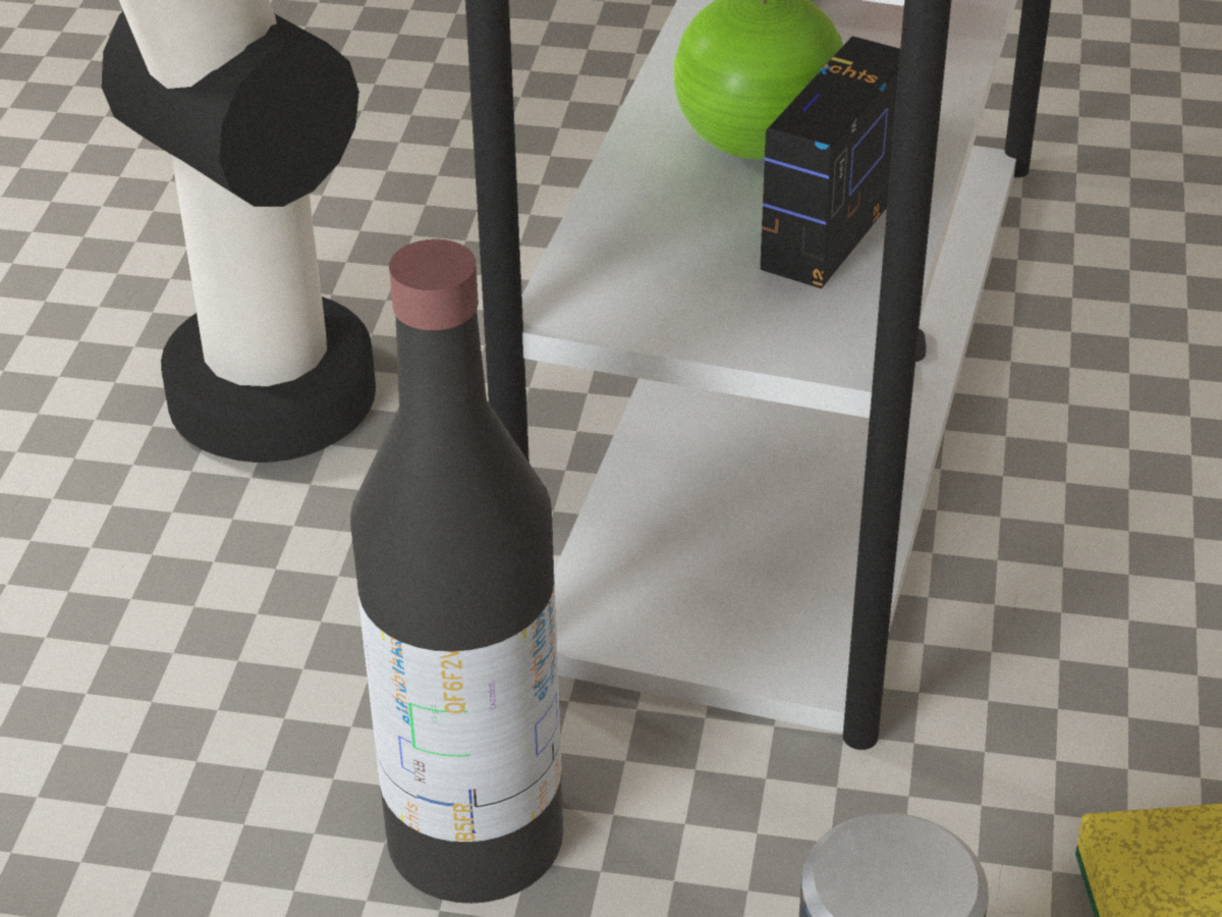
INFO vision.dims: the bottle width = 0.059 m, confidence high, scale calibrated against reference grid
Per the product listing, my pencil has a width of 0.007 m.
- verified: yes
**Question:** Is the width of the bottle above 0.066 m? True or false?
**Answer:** False

